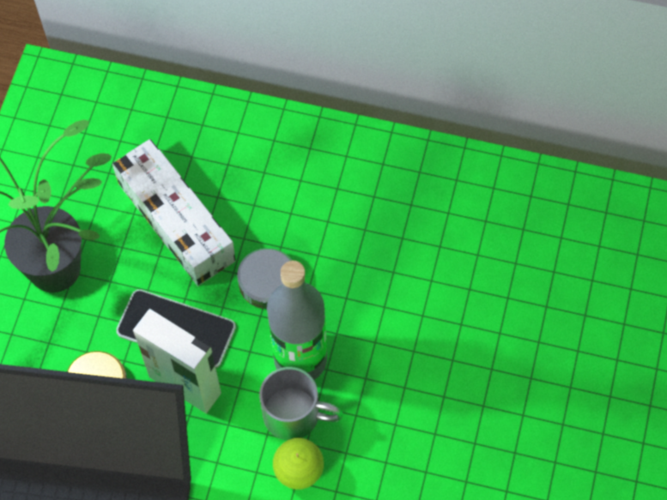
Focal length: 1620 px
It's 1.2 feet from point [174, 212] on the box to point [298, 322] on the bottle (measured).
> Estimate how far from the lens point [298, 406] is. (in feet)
approximately 8.4 feet
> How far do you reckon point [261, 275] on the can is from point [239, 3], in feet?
approximately 1.5 feet
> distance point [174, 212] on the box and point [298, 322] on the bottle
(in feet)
1.2 feet
